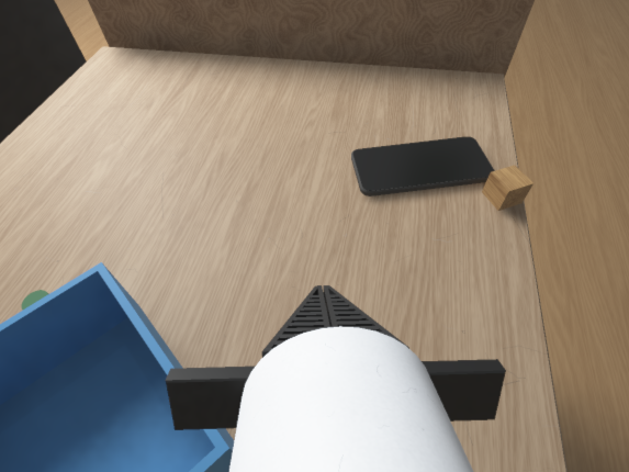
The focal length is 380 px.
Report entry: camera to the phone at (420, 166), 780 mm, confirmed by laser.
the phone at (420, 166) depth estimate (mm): 780
